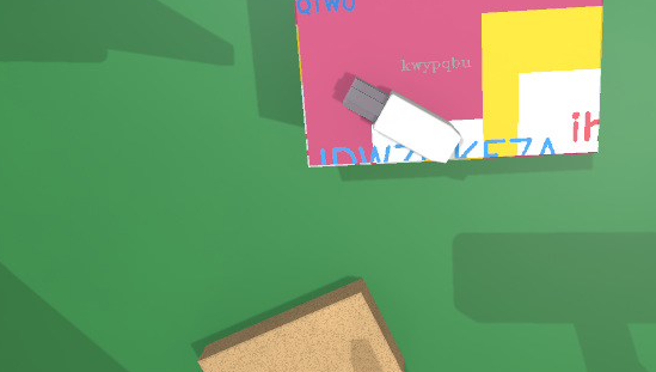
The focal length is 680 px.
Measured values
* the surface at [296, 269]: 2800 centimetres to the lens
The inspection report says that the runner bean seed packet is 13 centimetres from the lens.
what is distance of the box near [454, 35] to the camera 26.5 centimetres
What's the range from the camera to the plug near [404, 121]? 26.2 centimetres
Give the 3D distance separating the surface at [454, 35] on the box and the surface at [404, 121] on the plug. 4 centimetres
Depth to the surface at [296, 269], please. It looks closer to 38.1 centimetres, so I'd double-check that 2800 centimetres.
